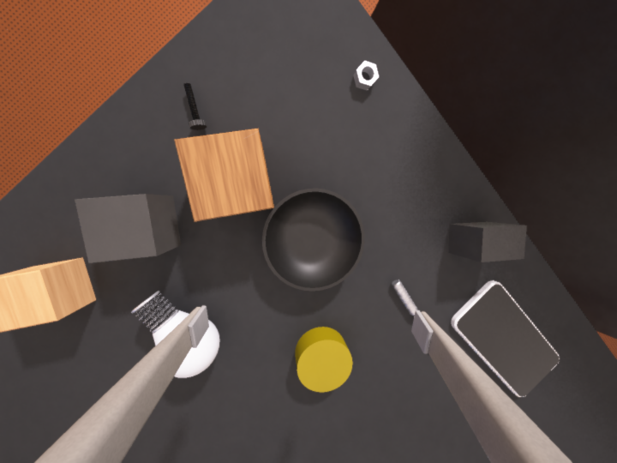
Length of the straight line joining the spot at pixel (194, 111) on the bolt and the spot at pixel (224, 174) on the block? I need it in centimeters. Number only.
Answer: 8.4
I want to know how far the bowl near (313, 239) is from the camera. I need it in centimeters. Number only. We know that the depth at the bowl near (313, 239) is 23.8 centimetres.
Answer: 23.8
